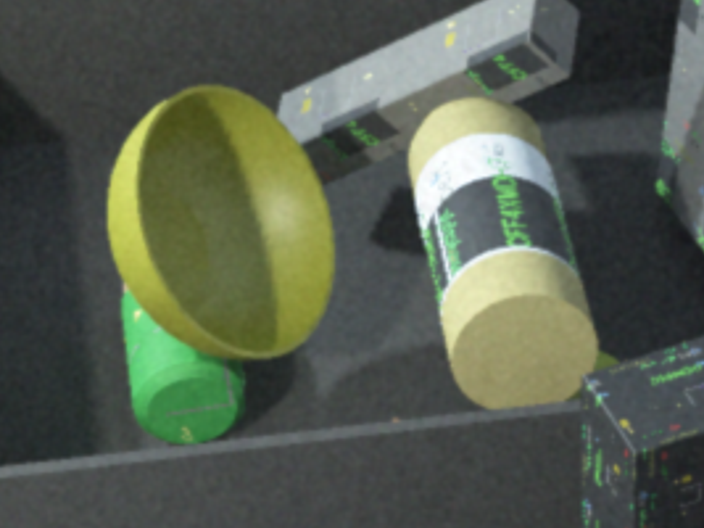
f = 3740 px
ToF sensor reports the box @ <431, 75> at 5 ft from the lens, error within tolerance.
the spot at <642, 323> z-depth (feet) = 5
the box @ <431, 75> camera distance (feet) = 5
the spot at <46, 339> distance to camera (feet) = 5
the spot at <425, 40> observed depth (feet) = 5
